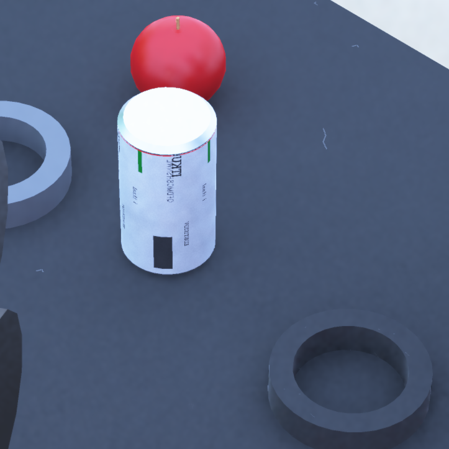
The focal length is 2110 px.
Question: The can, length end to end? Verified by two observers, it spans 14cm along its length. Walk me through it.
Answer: Physical span = 14.0 cm (as stated)
No estimate is needed, so the answer is 14.0 cm.
